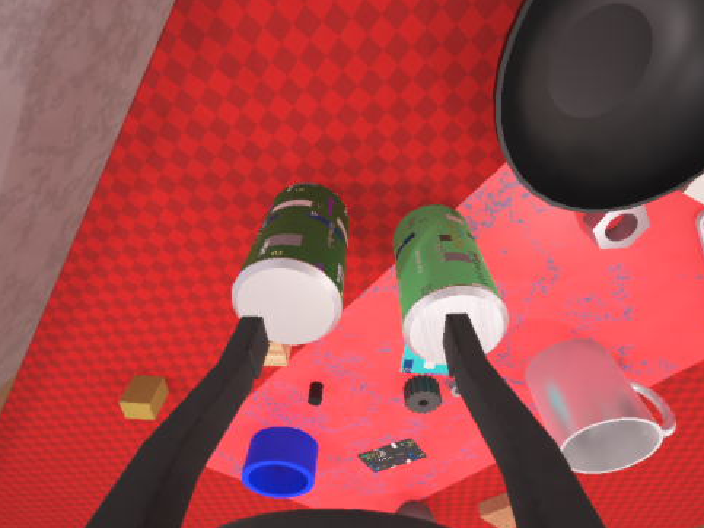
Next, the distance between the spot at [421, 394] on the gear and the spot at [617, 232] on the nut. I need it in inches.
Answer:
9.6 inches
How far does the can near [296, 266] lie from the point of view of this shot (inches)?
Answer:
8.5 inches
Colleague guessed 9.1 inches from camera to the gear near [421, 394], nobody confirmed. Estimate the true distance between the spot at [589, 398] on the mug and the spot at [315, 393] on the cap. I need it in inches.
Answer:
10.8 inches
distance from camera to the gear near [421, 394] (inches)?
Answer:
16.3 inches
